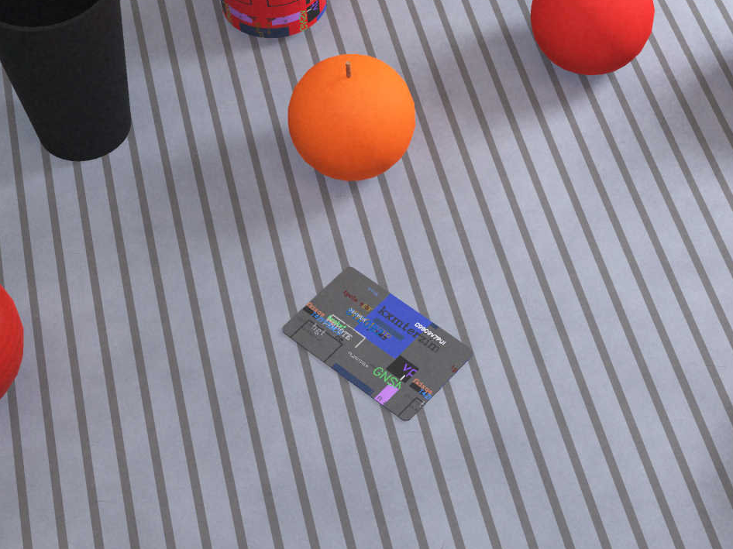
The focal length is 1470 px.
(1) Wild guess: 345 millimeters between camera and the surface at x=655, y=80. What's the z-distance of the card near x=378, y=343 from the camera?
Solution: 750 millimeters
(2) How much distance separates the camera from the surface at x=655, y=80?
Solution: 851 millimeters
